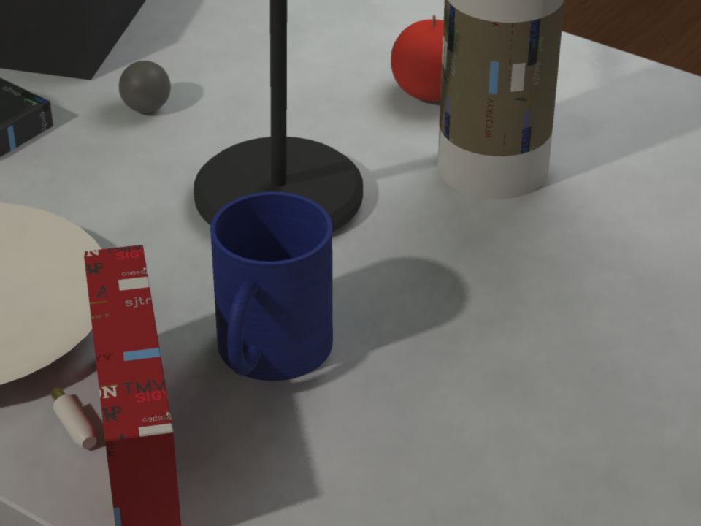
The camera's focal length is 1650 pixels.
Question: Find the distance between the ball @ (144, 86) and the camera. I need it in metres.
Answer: 1.343

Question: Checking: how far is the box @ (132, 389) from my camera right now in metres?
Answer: 0.967

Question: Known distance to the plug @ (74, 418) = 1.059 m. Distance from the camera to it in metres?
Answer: 1.059

